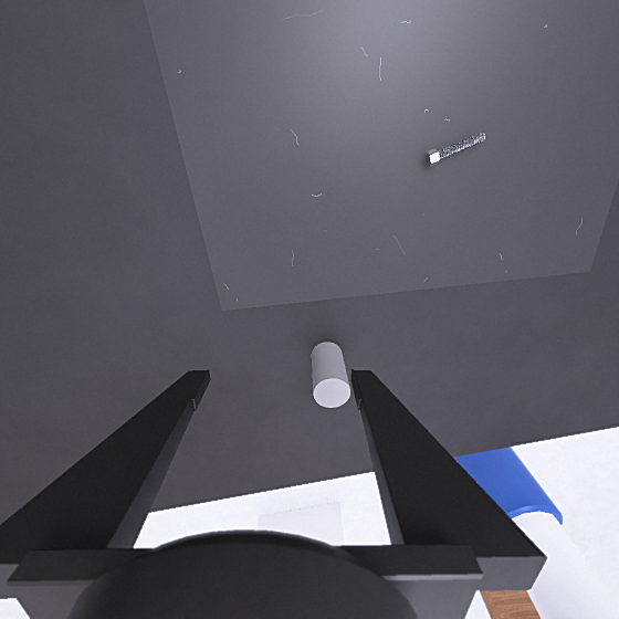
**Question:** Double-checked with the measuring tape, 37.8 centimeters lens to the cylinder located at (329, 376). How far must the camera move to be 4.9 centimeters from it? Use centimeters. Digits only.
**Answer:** 32.9

